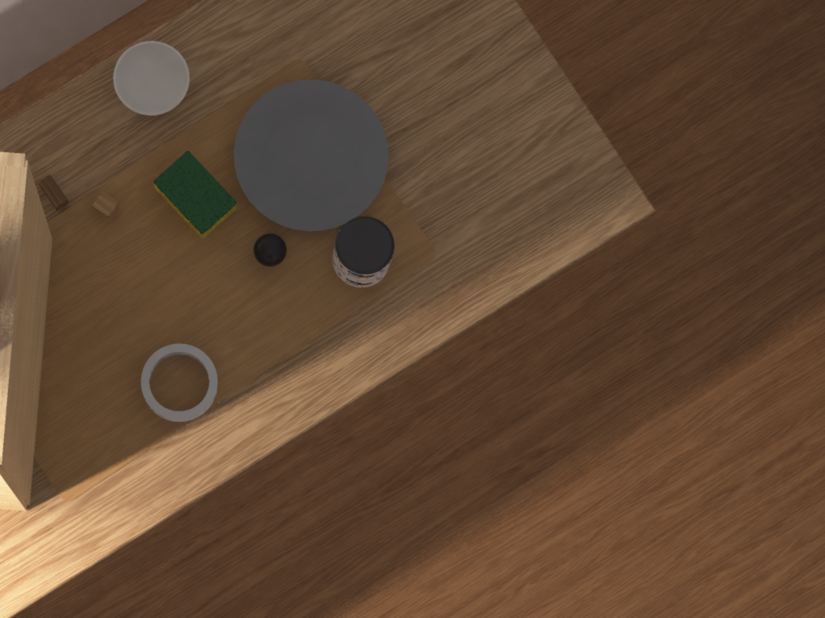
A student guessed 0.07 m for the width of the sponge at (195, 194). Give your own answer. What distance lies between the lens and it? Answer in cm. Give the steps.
Actual span ≈ 6.3 cm
Opposite edges: (177, 211), (213, 177)
Span in the image = √((213 - 177)² + (211 - 177)²) = 50 px
Focal length ≈ 3040 px
Depth = focal length · actual span / span in the image = 3040 · 6.3 / 50 = 383.0 cm
